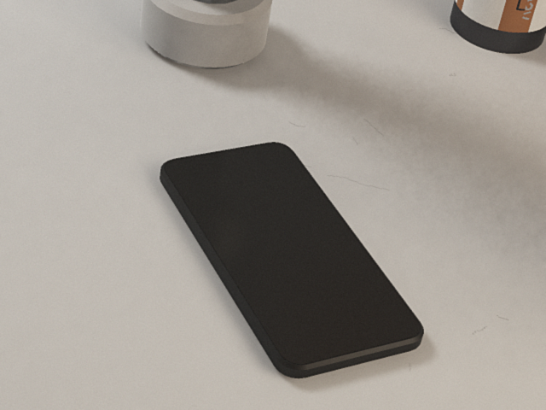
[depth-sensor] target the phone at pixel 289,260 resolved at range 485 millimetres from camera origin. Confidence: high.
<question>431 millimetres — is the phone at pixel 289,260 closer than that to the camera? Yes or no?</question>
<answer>No.</answer>
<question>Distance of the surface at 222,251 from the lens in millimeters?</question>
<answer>483</answer>
